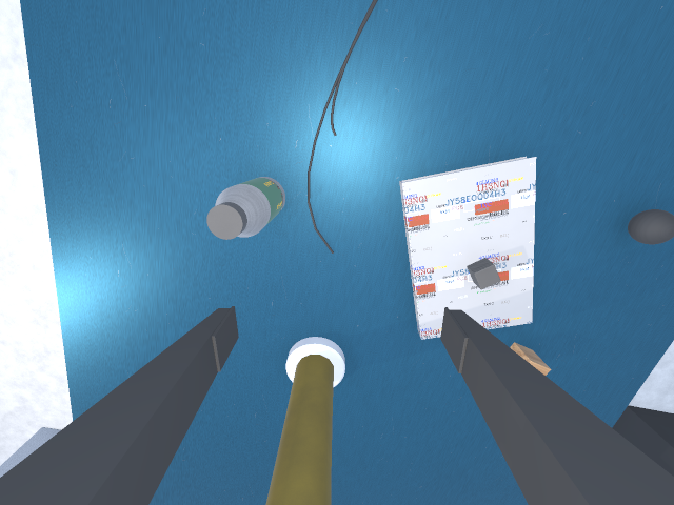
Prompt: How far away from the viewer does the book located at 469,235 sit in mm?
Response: 369

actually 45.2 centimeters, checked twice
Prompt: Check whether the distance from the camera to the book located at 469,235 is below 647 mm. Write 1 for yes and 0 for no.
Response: 1

